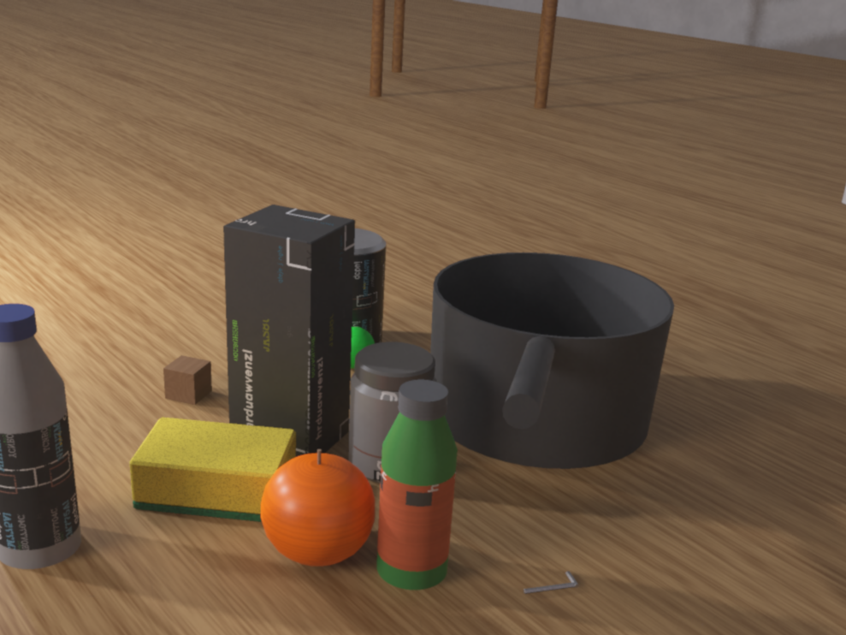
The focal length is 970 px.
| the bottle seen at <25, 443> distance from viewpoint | 597 mm. |
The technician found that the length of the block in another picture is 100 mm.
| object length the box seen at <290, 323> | 169 mm. |
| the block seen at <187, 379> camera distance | 841 mm. |
